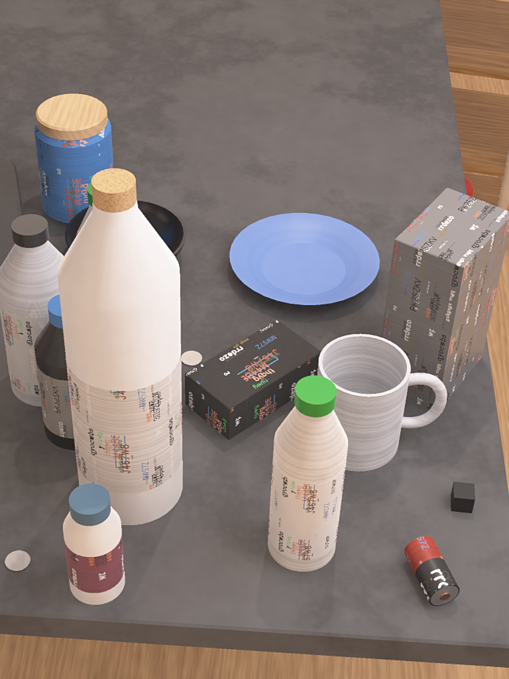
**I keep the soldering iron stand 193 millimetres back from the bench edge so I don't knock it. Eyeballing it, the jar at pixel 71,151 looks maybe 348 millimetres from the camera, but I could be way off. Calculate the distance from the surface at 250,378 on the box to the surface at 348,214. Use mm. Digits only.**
334

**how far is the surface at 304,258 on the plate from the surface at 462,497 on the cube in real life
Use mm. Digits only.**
360

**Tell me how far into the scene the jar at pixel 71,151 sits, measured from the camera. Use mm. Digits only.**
1204

